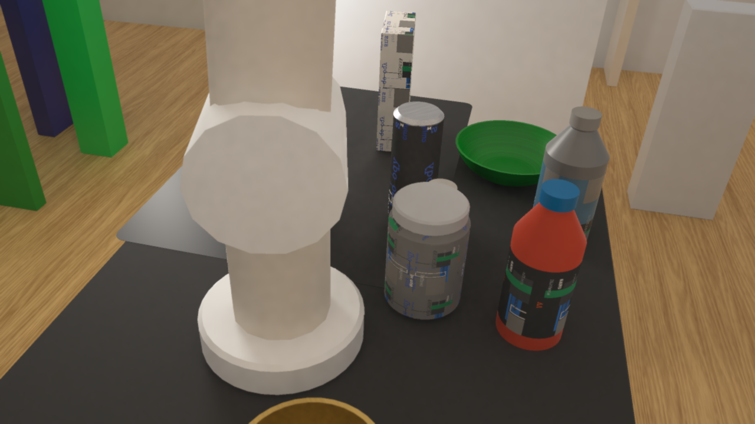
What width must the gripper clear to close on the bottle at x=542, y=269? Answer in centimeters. 5.9 centimeters
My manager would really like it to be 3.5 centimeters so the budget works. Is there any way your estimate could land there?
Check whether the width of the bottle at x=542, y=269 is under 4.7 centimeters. No
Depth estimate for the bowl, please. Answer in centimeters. 87 centimeters
